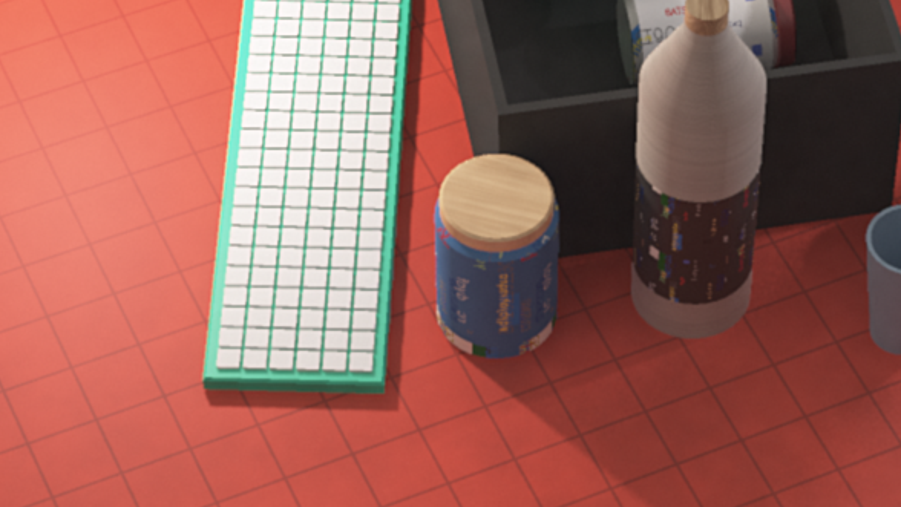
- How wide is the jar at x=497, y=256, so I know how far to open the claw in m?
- ~0.09 m
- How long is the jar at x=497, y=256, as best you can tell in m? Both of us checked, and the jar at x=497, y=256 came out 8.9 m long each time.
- Roughly 0.15 m. The 8.9 m figure must have the wrong number or unit.
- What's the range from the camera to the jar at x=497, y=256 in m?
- ~2.7 m
